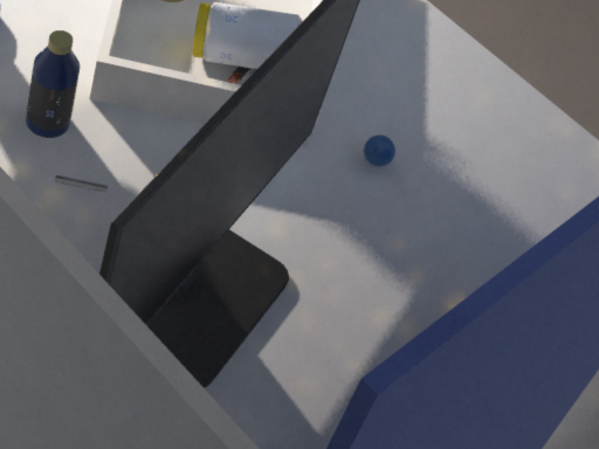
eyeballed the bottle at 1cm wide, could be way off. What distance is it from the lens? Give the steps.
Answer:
True span ~ 5.5 cm
Edges: (32, 80), (75, 87)
Span in the image = sqrt((75 - 32)**2 + (87 - 80)**2) = 44 px
Focal length ~ 1410 px
Depth = focal length * true span / span in the image = 1410 * 5.5 / 44 = 176.2 cm
